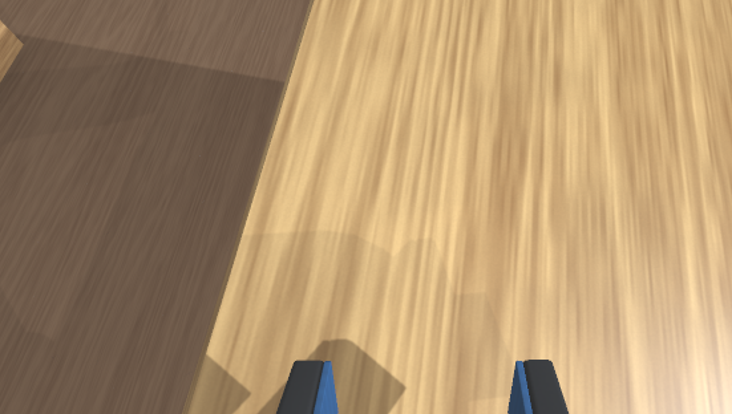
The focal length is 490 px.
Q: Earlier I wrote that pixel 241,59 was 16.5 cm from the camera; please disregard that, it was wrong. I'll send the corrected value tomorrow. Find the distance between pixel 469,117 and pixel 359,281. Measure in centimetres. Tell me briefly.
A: Straight-line distance, pixel 469,117 to pixel 359,281: 7.1 cm.
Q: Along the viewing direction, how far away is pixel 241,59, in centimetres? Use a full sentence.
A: The depth at pixel 241,59 is 118.4 cm.
